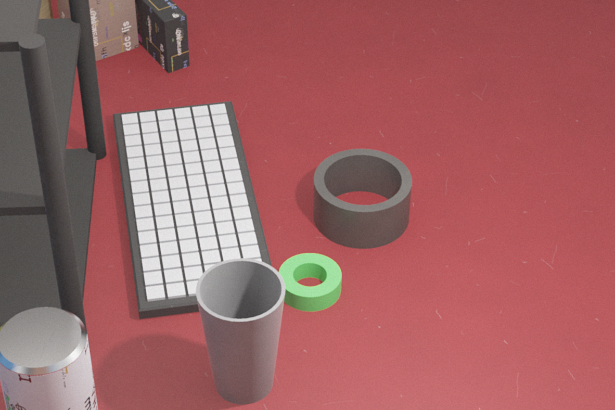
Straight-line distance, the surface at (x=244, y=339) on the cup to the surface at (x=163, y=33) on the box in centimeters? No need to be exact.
51 cm
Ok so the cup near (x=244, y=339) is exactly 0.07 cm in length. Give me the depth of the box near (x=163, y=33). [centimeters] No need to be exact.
150 cm
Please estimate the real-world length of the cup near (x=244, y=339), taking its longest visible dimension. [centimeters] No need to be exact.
About 13 cm, going by the photo. Is 0.07 cm a typo?
